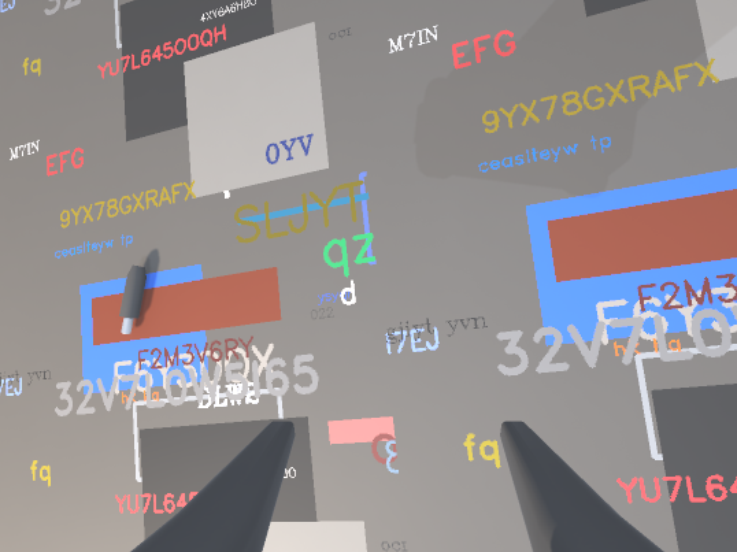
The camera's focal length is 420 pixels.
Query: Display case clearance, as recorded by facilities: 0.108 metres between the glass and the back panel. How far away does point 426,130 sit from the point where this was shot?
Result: Approximately 0.247 metres.
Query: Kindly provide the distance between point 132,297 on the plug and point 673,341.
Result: I'd say 0.314 metres.
